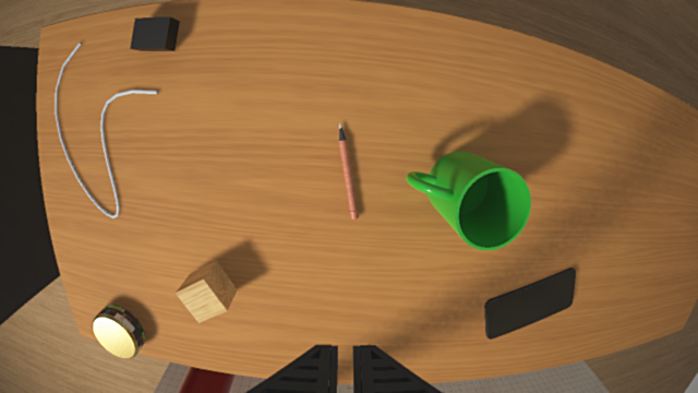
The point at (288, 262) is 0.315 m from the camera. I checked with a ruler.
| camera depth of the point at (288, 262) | 0.315 m |
